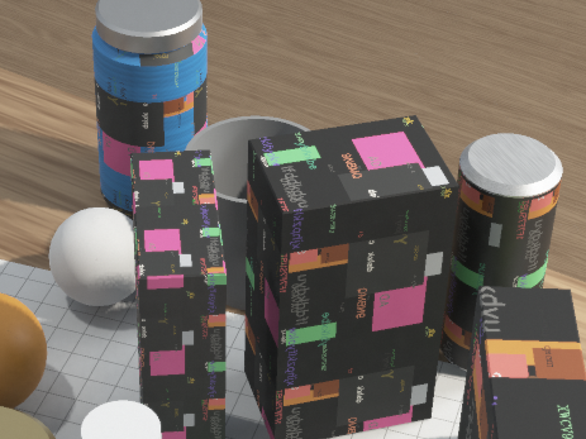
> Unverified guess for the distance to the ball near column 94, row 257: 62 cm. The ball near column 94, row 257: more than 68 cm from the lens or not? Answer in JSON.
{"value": true}
